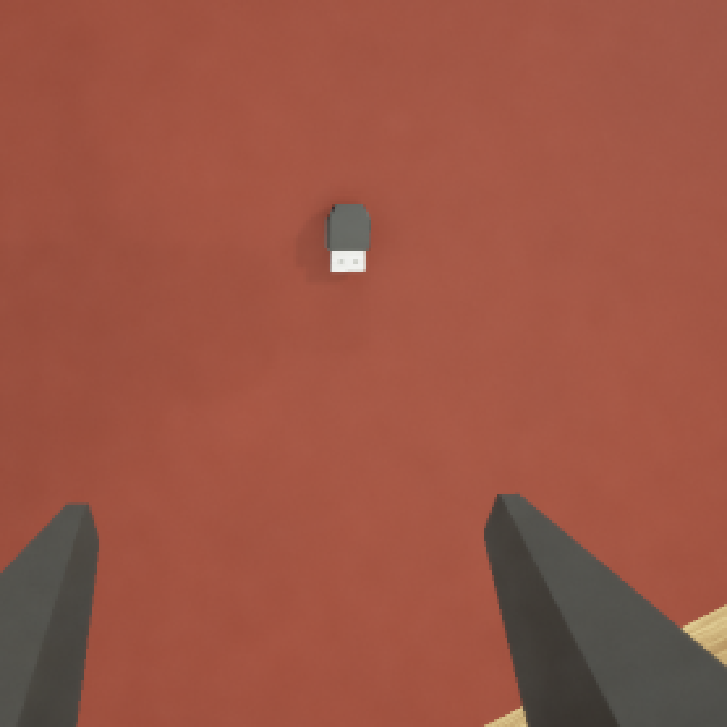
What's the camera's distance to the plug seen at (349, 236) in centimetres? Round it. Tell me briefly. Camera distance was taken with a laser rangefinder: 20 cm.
You said it's 20 cm.
